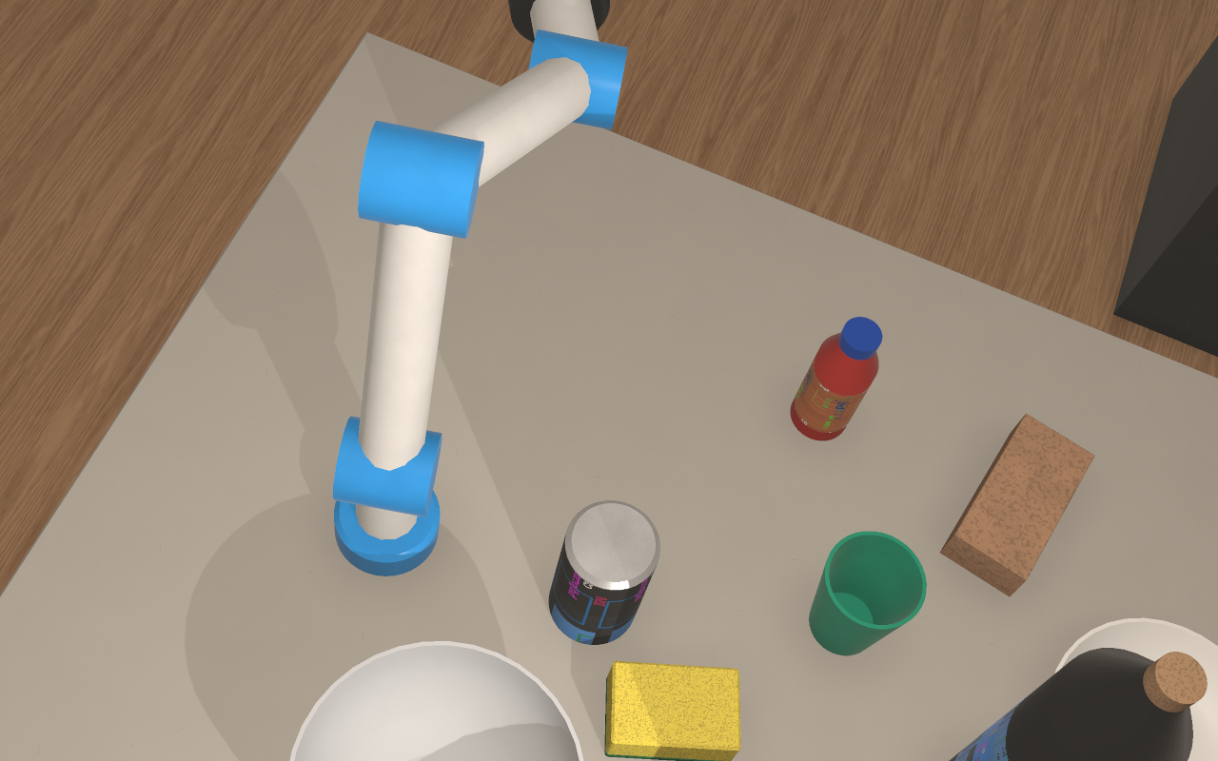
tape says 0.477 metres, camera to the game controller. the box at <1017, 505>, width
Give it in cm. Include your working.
Depth ≈ 122.2 cm
Edges: (981, 483), (1055, 527)
Size in pixels = √((1055 - 981)² + (527 - 483)²) = 86 px
Focal length ≈ 1570 px
Physical size = depth · size in pixels / focal length = 122.2 · 86 / 1570 = 6.7 cm
